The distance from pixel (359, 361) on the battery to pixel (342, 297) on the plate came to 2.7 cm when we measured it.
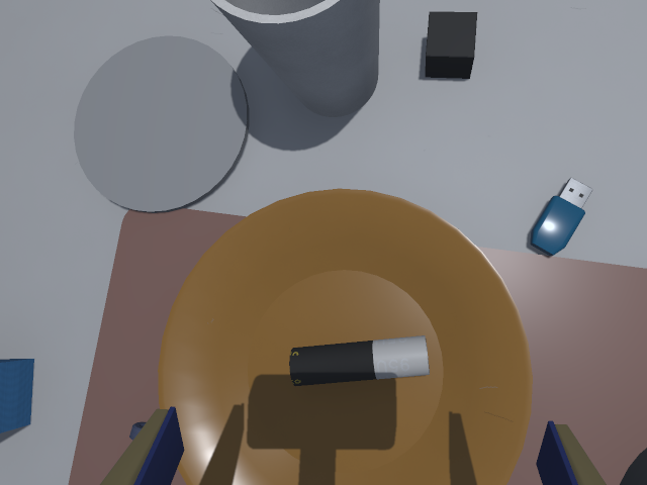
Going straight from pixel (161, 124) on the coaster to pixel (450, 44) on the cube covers 12 cm.
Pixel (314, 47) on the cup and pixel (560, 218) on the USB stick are 10.3 cm apart.
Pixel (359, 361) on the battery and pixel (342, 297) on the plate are 2.7 cm apart.
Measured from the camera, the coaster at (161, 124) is 21.3 cm away.
